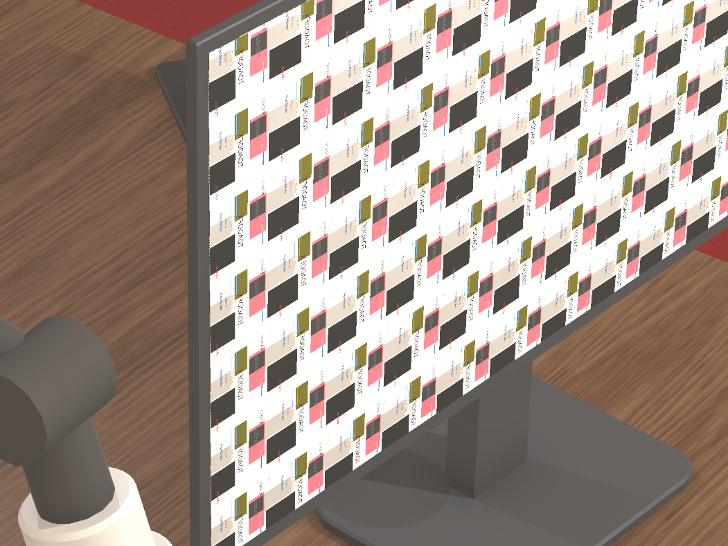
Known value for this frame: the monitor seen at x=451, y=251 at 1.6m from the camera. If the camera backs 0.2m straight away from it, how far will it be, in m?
1.8m.
